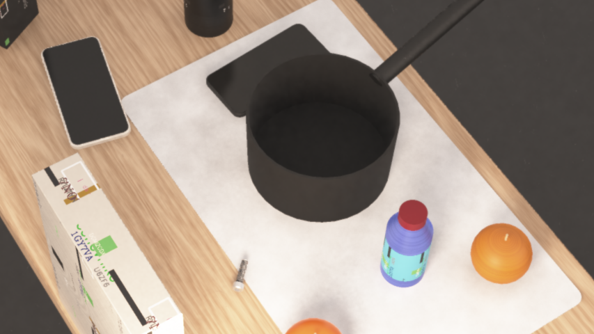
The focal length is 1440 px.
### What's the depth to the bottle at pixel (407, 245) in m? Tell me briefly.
Close to 1.5 metres.

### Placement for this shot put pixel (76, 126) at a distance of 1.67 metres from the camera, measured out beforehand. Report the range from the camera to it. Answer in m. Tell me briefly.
The camera is 1.67 metres from pixel (76, 126).

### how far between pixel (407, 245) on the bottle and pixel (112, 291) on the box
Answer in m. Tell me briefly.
0.36 metres

